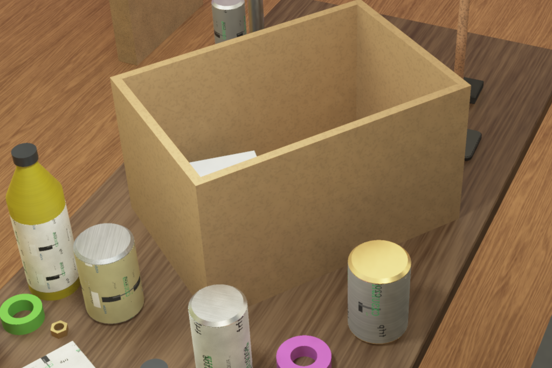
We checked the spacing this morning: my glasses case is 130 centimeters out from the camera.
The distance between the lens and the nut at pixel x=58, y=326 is 131.4 centimeters.
